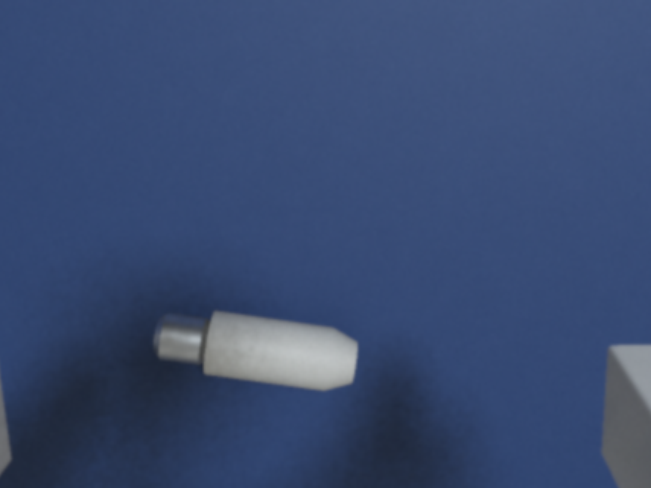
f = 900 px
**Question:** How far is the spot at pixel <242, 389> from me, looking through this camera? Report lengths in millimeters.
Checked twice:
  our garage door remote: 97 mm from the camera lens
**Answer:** about 252 mm

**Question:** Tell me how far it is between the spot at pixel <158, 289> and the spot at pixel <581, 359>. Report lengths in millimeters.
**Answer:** about 117 mm

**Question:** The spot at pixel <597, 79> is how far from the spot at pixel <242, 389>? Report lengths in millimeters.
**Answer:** about 126 mm

